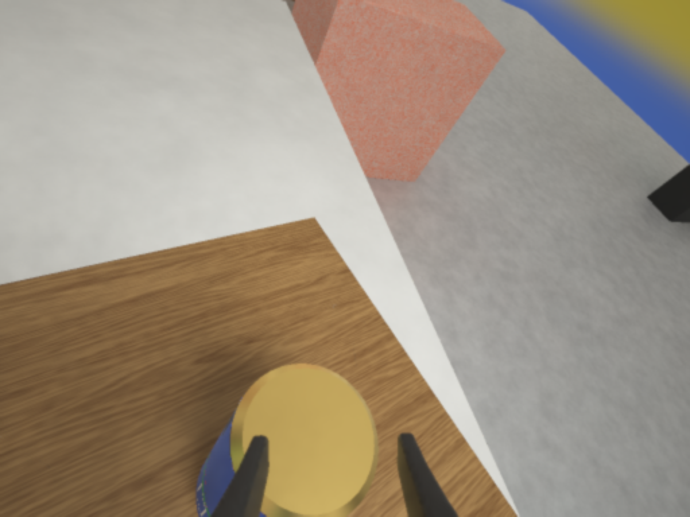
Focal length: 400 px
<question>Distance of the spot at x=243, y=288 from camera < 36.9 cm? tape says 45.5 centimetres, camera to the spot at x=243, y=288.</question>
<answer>no</answer>
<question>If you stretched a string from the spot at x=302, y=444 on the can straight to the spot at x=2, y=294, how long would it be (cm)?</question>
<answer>31.9</answer>
